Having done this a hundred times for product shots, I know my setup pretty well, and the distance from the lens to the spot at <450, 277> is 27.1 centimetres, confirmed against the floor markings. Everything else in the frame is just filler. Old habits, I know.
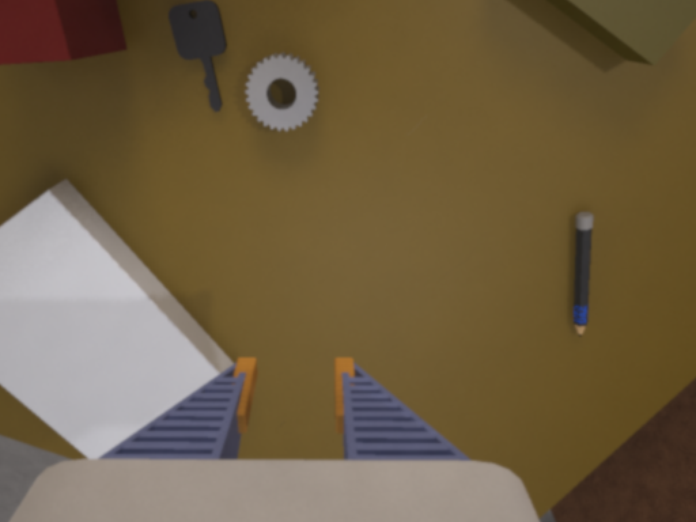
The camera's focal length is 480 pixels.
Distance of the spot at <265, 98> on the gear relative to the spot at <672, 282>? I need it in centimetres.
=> It comes to 23.6 centimetres.
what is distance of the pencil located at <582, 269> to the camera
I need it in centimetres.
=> It's 26.1 centimetres away.
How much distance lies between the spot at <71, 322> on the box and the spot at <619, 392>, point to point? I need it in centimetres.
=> I get 32.7 centimetres.
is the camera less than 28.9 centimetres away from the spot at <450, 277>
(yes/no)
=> Yes.
